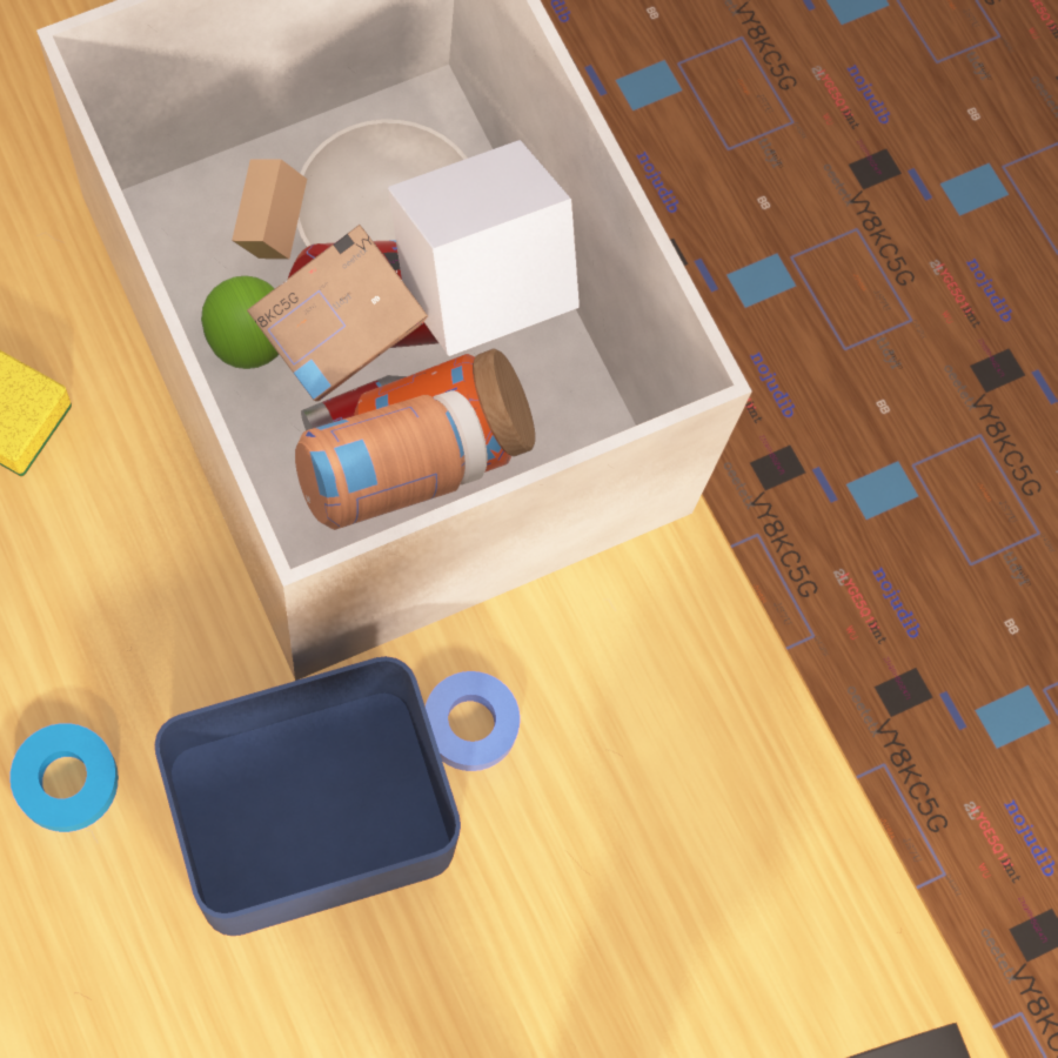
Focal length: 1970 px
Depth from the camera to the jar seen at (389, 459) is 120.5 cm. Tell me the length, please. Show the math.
Depth ≈ 120.5 cm (as stated)
Endpoints: (300, 486), (482, 431)
Span in pixels = √((482 - 300)² + (486 - 431)²) = 190 px
Physical span = depth · span in pixels / focal length = 120.5 · 190 / 1970 = 11.6 cm
